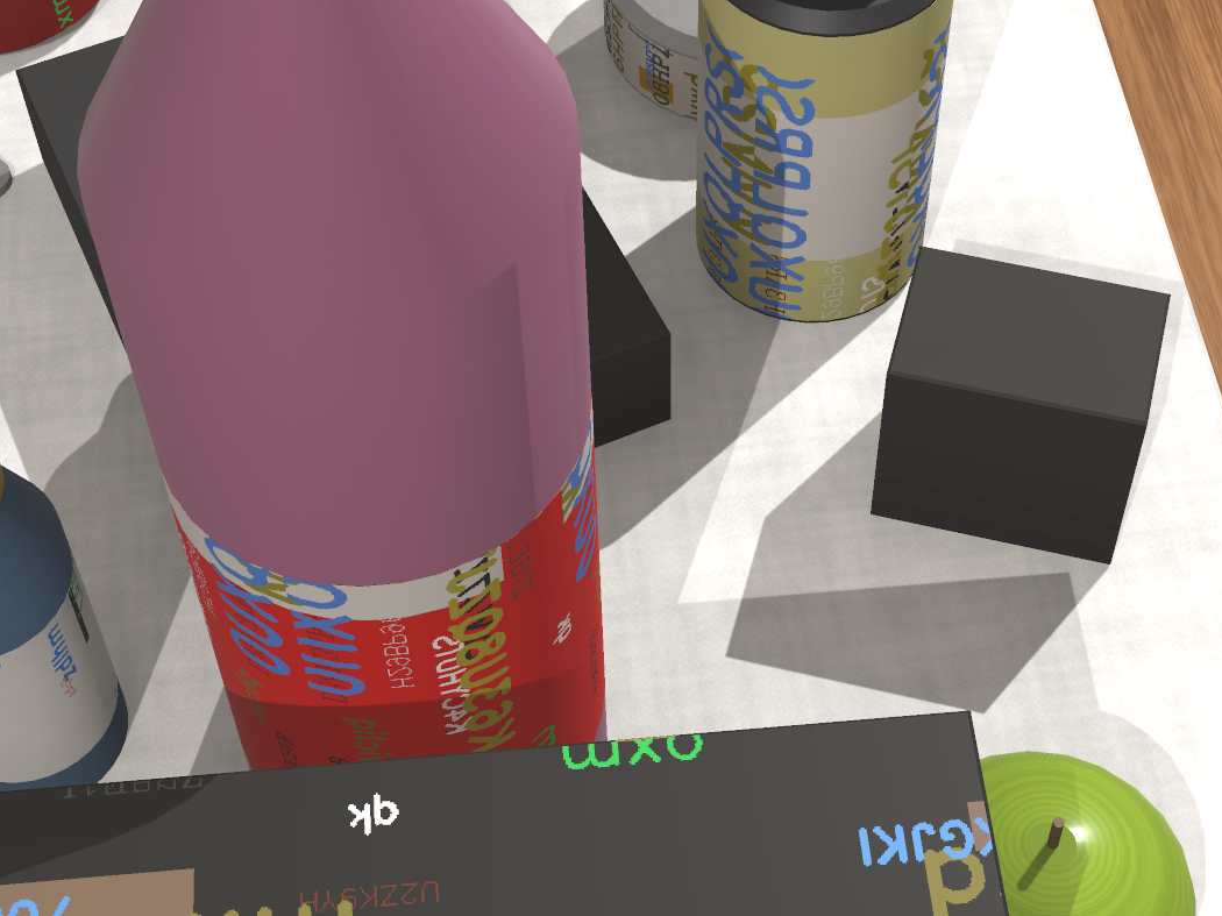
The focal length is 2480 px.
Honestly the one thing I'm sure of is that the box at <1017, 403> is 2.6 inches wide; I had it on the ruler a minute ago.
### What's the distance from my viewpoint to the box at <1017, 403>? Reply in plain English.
The depth is 24.6 inches.

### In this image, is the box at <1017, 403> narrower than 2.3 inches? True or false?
false

